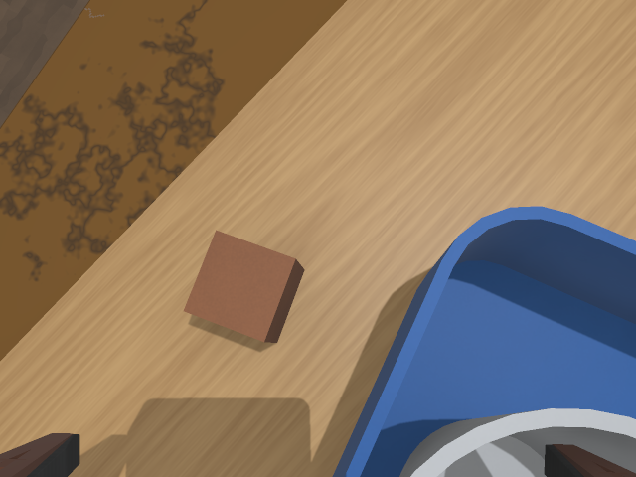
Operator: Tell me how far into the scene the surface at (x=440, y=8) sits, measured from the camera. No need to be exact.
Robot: Its depth is about 21 cm.
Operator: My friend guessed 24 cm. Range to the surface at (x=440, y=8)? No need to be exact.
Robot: 21 cm or so.
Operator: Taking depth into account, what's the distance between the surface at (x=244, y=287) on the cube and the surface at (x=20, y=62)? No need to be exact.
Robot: About 110 cm, straight-line.
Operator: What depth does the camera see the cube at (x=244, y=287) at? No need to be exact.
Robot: It's about 17 cm away.
